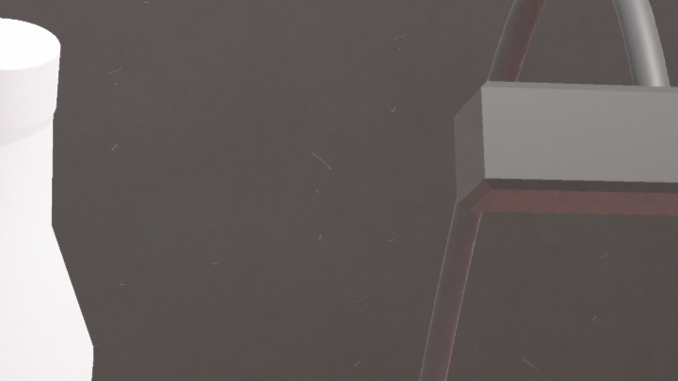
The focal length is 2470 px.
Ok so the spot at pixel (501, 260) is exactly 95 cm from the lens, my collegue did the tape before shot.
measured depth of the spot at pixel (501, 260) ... 95 cm
